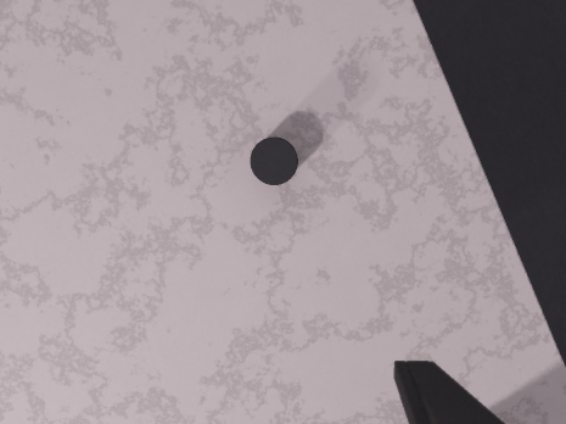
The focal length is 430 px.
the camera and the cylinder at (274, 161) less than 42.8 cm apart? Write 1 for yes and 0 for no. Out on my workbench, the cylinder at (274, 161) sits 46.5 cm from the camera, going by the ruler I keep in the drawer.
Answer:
0
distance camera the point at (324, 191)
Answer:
52.9 cm from the camera.
